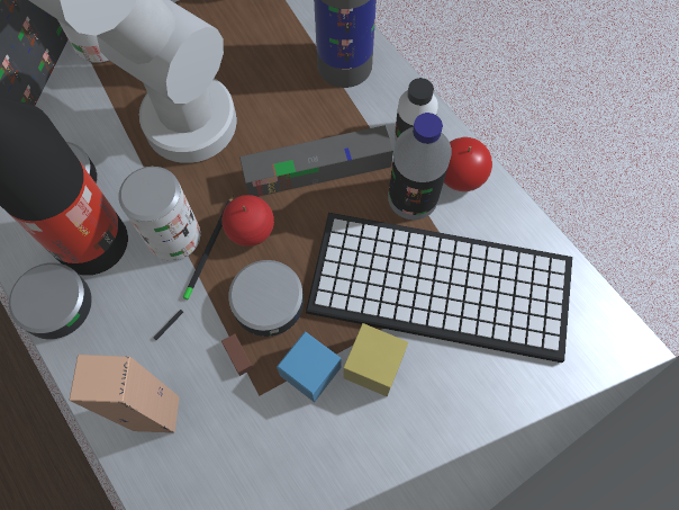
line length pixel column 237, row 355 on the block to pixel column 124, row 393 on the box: 0.2 m
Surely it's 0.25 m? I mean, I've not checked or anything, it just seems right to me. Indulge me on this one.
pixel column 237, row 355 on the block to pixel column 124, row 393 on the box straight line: 0.2 m
